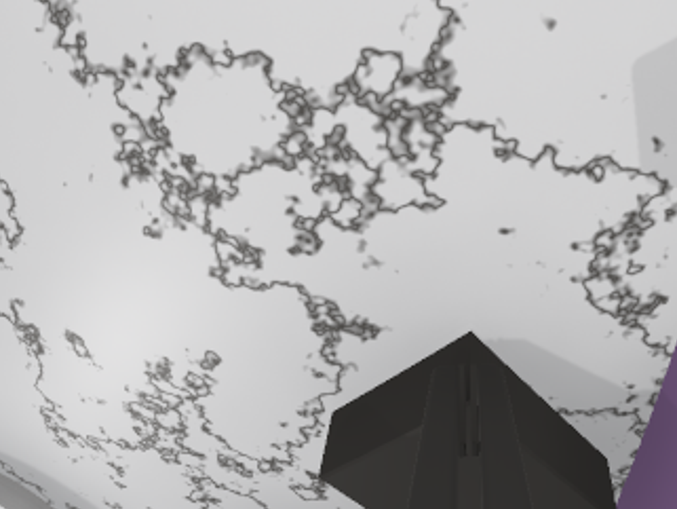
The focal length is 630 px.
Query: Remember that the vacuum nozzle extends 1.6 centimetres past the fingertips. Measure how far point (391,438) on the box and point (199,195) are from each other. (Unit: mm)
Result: 74 millimeters
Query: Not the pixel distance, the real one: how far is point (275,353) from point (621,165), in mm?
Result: The distance is about 103 millimeters.
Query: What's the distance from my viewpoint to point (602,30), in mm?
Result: It's roughly 110 millimeters from the lens.
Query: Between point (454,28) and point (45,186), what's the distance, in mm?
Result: About 112 millimeters apart.
